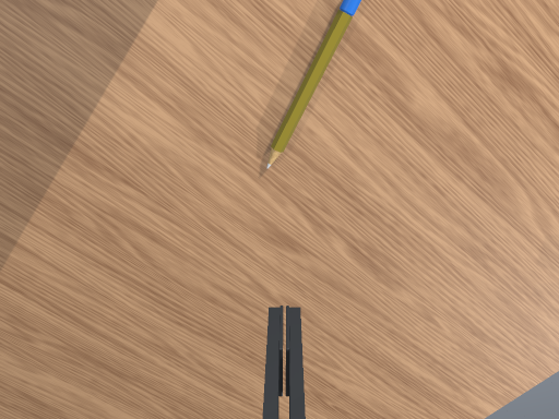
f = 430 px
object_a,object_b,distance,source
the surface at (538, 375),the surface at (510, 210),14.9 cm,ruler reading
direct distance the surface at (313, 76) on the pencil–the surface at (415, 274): 14.5 cm
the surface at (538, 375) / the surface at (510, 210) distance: 14.9 cm
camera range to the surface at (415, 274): 27.8 cm
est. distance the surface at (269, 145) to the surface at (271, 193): 3 cm
